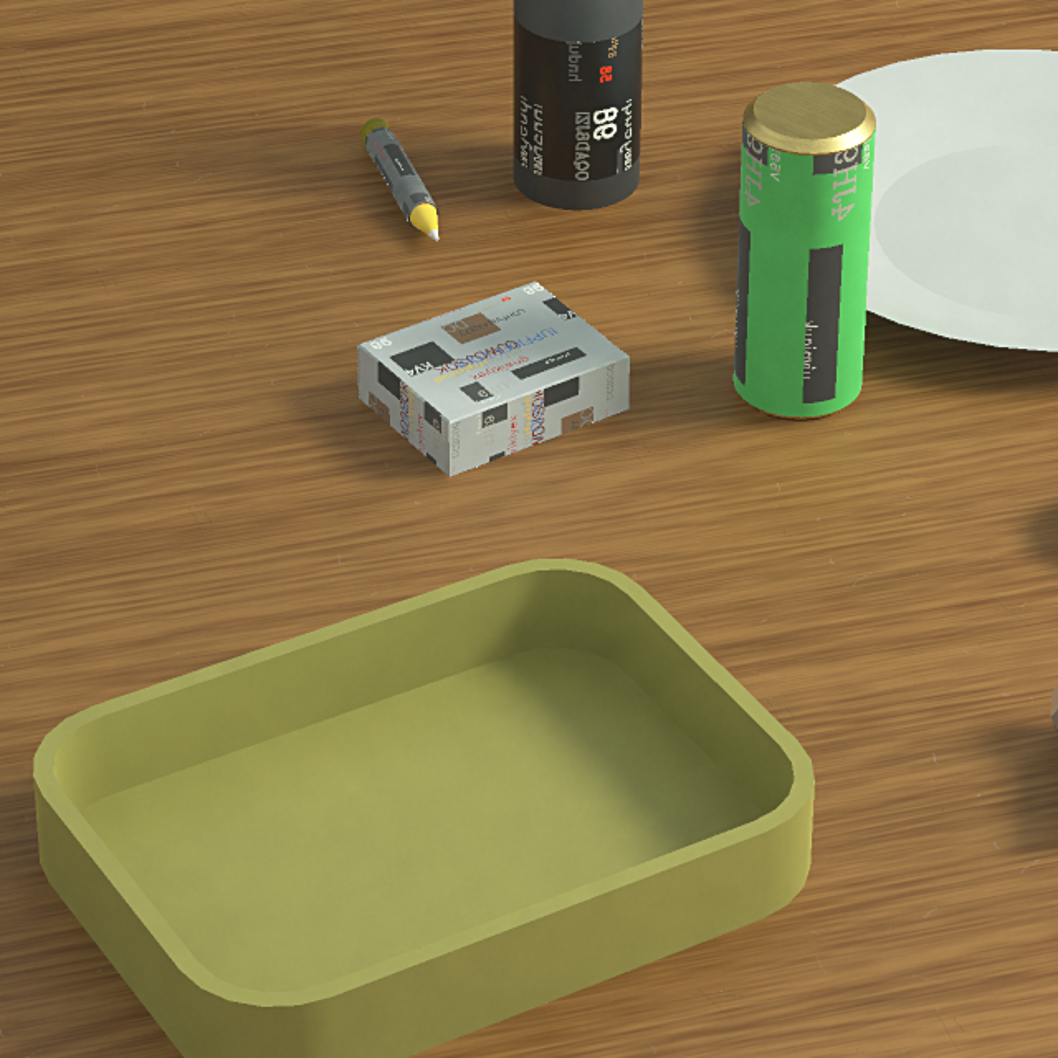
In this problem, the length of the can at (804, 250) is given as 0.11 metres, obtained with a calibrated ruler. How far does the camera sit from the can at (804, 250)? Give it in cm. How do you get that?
Actual span = 11.0 cm (your figure)
Edges: (796, 421), (811, 84)
Apparent span = √((811 - 796)² + (421 - 84)²) = 337 px
Focal length ≈ 4520 px
Depth = focal length × actual span / apparent span = 4520 × 11.0 / 337 = 147.5 cm
